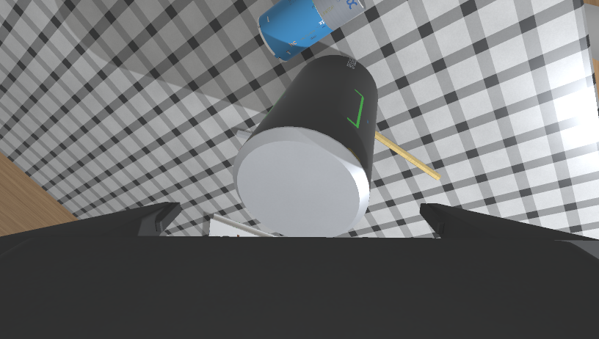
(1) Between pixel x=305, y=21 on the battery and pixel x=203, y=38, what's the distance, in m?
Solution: approx. 0.096m
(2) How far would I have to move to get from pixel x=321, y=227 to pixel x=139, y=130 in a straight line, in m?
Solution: approx. 0.243m
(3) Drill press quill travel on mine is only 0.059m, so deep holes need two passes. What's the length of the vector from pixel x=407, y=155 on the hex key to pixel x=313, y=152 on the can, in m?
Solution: approx. 0.145m
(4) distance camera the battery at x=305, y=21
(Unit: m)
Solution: approx. 0.18m
